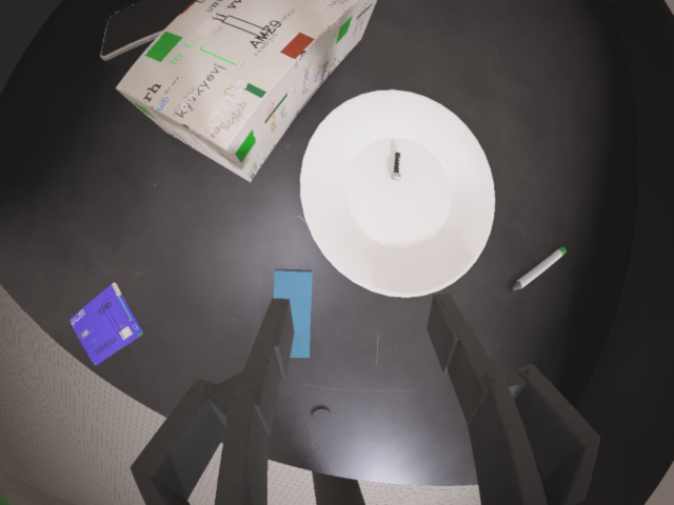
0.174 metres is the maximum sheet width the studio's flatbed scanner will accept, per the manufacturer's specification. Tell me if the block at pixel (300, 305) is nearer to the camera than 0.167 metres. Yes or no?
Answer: No
